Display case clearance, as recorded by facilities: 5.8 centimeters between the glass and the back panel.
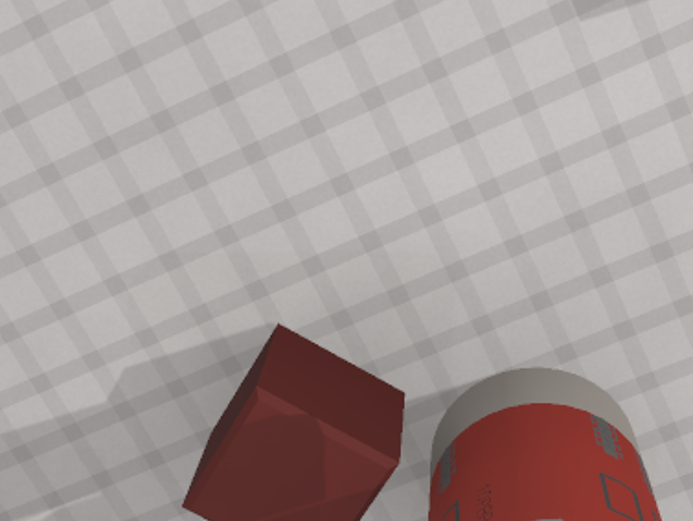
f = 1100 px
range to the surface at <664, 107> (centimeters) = 19.9
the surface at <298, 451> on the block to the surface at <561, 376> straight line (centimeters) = 5.6
